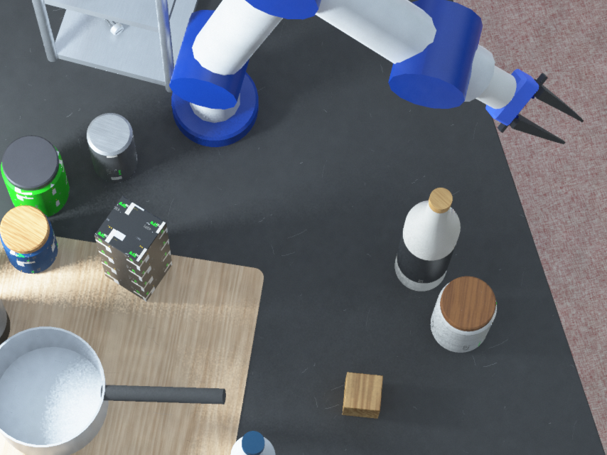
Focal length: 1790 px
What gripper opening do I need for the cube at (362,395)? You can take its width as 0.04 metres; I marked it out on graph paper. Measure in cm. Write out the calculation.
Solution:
Physical span = 4.0 cm (your figure)
There's nothing to calculate: the width is 4.0 cm.
